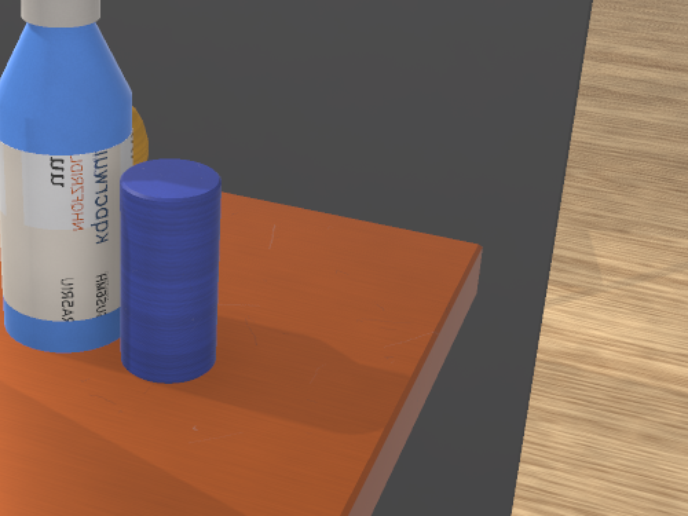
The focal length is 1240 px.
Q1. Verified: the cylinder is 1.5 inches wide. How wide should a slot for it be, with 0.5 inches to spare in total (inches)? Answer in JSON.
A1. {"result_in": 2}

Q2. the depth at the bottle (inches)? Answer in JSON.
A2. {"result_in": 18.9}

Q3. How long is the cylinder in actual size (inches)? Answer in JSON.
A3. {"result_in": 3.5}

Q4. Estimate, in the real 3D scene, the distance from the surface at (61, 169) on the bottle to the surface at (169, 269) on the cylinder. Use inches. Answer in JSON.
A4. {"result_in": 2.2}

